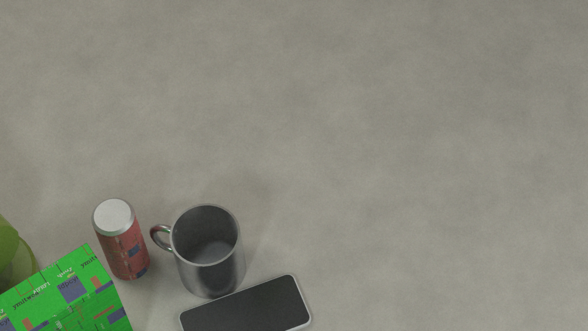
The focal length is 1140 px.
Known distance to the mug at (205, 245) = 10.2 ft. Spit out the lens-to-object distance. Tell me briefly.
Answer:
The distance between the lens and the mug at (205, 245) is 10.2 ft.
